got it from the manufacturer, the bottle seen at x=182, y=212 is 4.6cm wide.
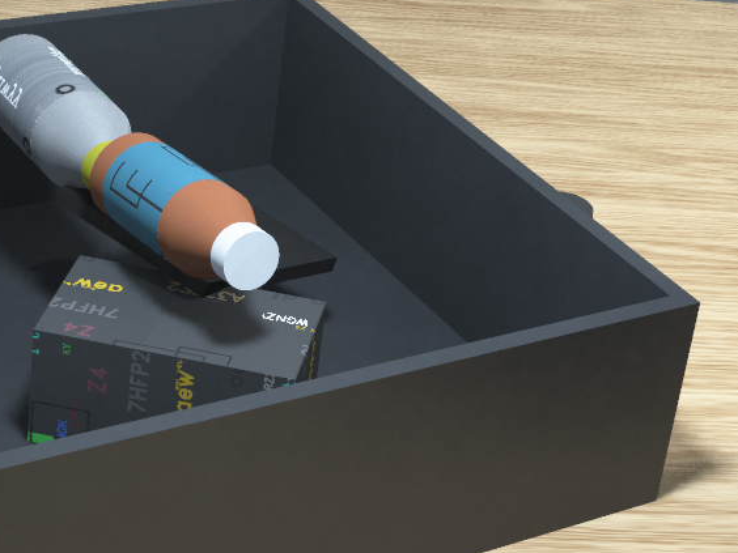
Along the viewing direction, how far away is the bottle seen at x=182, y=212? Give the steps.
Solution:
Real size: about 4.6 cm (your figure)
Opposite edges: (157, 253), (212, 177)
Size in the image = sqrt((212 - 157)^2 + (253 - 177)^2) = 94 px
Focal length: about 2180 px
Distance from the camera = focal length * real size / size in the image = 2180 * 4.6 / 94 = 106.7 cm
